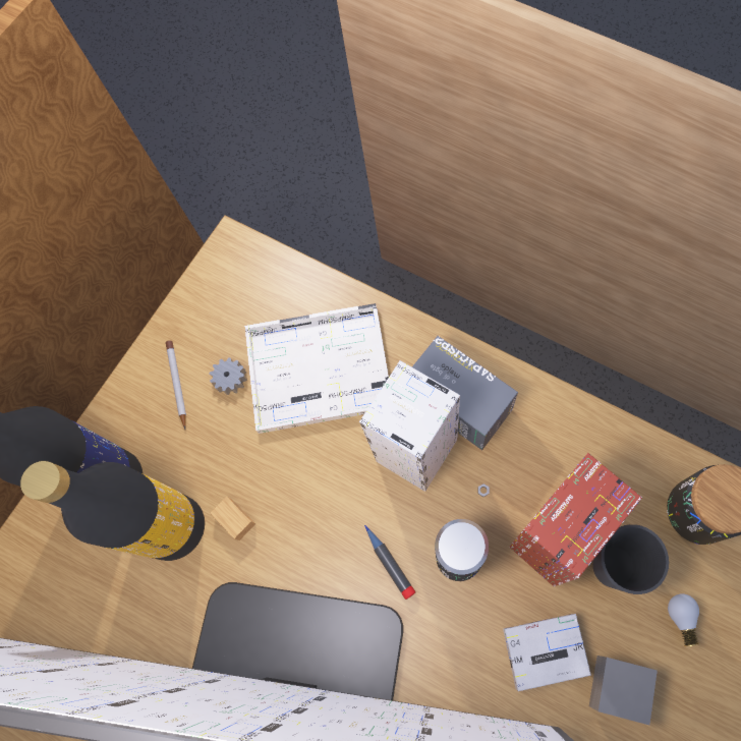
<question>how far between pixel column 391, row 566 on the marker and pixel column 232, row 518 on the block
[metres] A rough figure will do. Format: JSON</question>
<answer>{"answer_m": 0.19}</answer>
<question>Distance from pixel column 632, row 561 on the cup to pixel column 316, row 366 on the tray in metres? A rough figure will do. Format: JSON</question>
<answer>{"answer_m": 0.44}</answer>
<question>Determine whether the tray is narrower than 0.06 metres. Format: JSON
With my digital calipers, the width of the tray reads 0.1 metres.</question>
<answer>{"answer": false}</answer>
